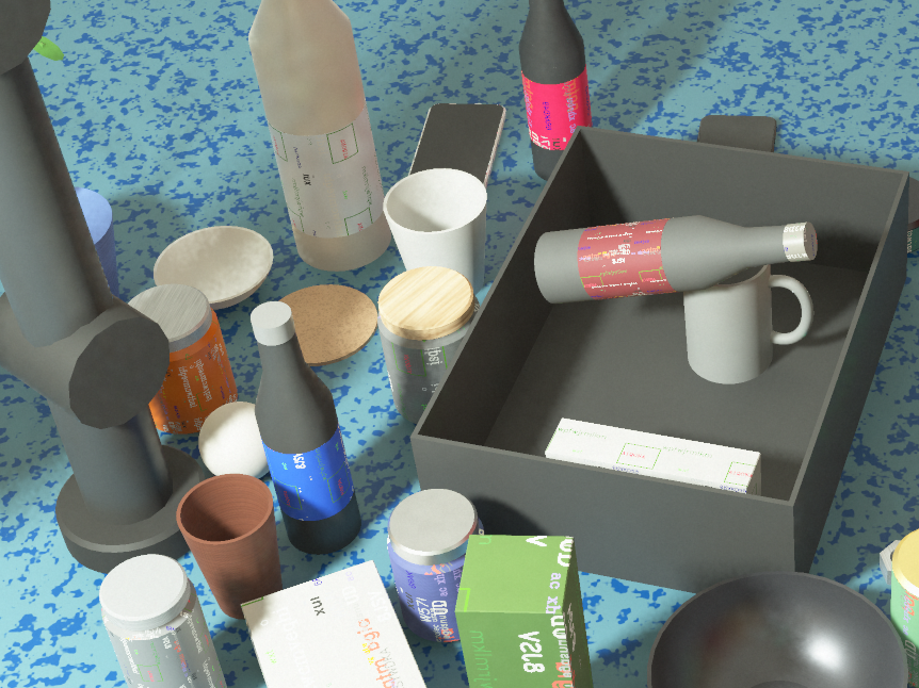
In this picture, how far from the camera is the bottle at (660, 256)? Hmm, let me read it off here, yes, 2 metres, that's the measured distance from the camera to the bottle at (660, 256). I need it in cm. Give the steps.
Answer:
Depth = 200.0 cm (from the question)
There's nothing to calculate: the depth is 200.0 cm.
